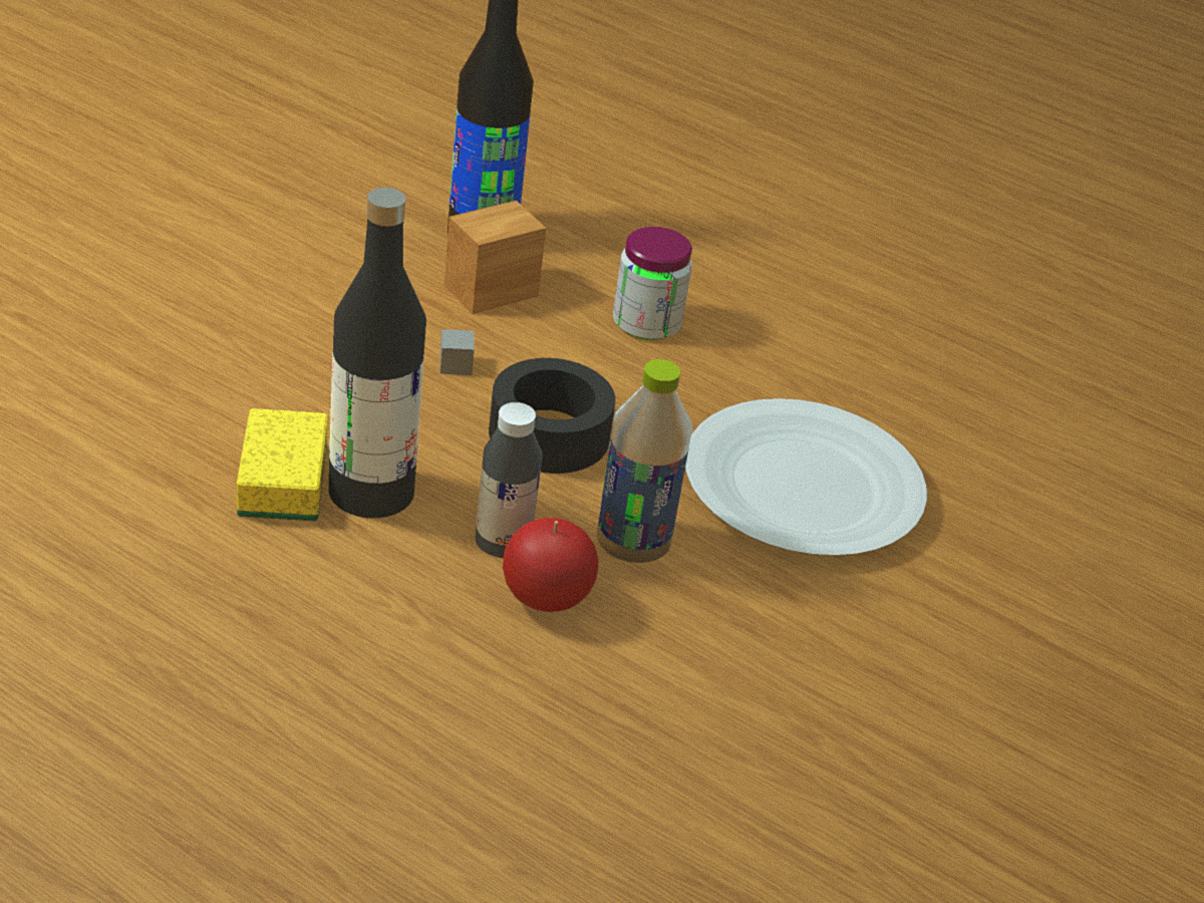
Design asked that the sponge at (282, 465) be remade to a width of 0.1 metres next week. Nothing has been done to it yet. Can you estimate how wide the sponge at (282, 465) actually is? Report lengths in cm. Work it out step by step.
Distance ≈ 159.4 cm
Opposite edges: (241, 462), (323, 467)
Apparent size = √((323 − 241)² + (467 − 462)²) = 82 px
Focal length ≈ 1850 px
Real size = distance × apparent size ÷ focal length = 159.4 × 82 ÷ 1850 = 7.1 cm
